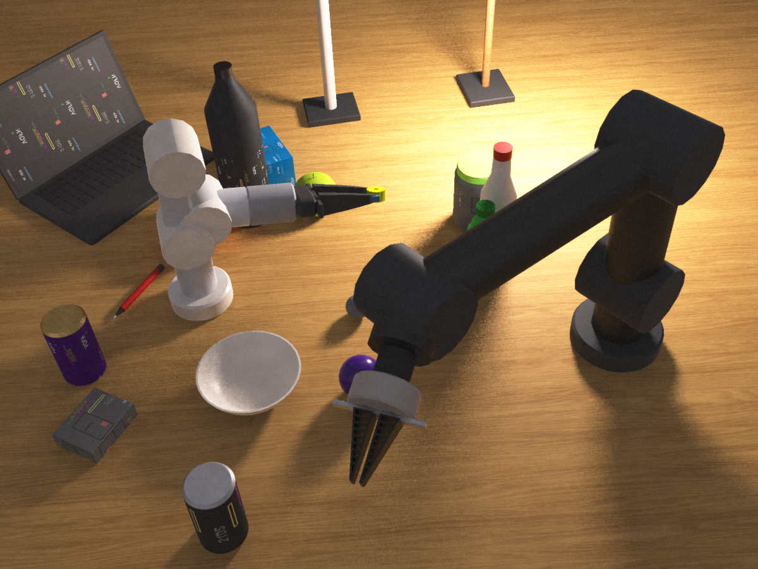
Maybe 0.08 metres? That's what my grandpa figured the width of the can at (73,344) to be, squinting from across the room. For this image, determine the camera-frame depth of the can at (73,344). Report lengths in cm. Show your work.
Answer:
Real size ≈ 6.5 cm
Edge pixels: (53, 355), (94, 335)
Apparent size = √((94 - 53)² + (355 - 335)²) = 46 px
Focal length ≈ 830 px
Depth = focal length · real size / apparent size = 830 · 6.5 / 46 = 117.3 cm
